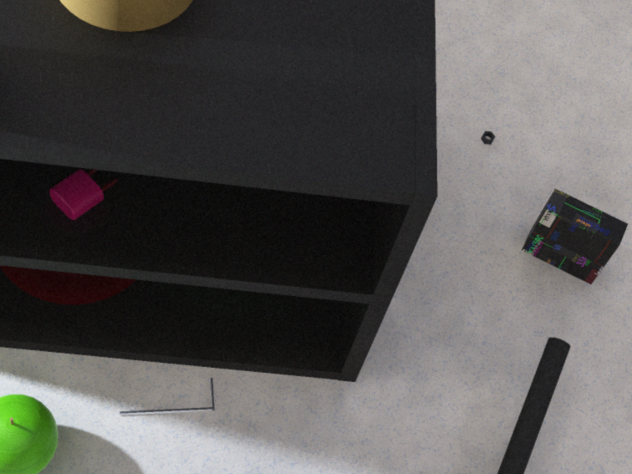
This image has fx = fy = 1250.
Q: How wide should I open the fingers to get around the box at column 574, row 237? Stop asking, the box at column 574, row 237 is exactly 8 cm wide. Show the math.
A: True size = 8.0 cm (from the question)
So the width is 8.0 cm.
